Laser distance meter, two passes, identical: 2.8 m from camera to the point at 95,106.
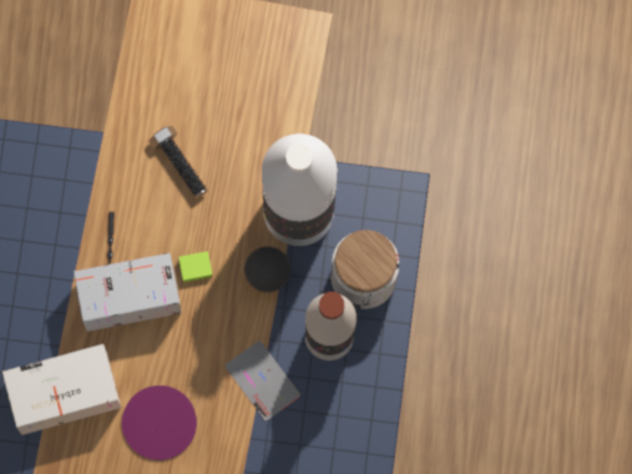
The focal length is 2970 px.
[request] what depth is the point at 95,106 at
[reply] 2.8 m
